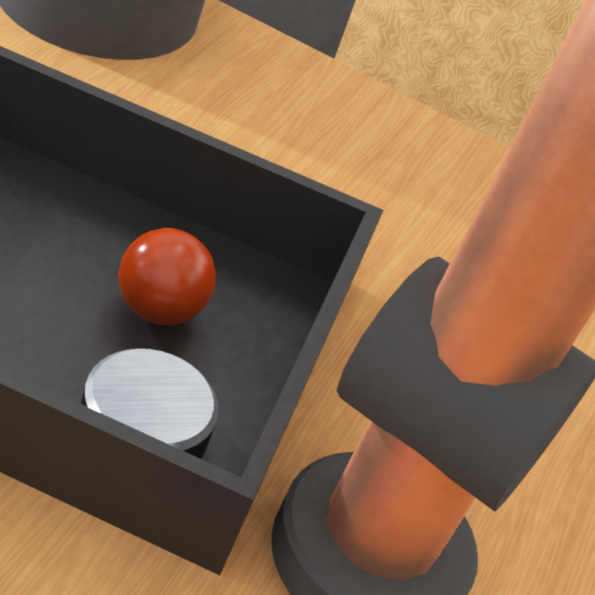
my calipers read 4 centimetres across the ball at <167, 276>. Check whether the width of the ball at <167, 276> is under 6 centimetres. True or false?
True
